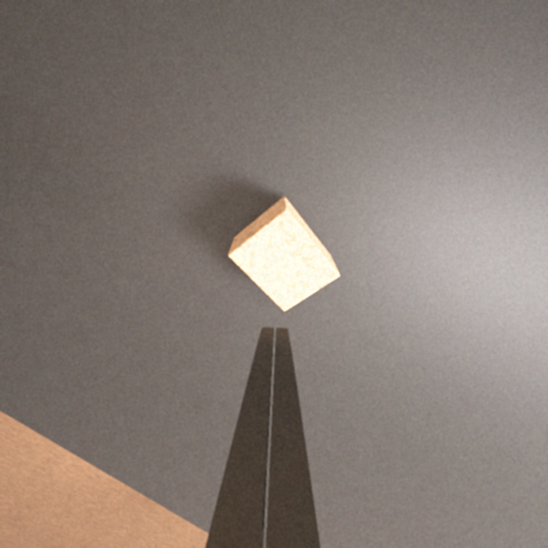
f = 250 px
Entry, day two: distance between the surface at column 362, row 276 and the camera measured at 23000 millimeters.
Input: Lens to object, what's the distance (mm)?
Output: 23000 millimeters can't be right. It looks like about 224 millimeters.
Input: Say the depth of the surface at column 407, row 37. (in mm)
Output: 145 millimeters
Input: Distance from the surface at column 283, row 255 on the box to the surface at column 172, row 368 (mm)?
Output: 202 millimeters
